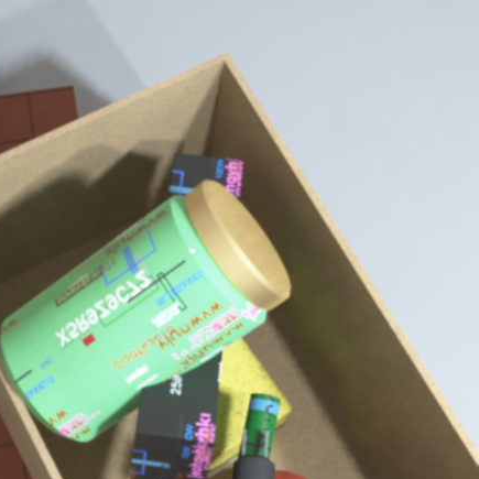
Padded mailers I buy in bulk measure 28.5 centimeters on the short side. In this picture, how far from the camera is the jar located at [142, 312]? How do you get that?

True size ≈ 15.4 cm
Opposite edges: (23, 402), (260, 228)
Apparent size = sqrt((260 - 23)^2 + (402 - 228)^2) = 294 px
Focal length ≈ 1360 px
Distance = focal length * true size / apparent size = 1360 * 15.4 / 294 = 71.2 cm
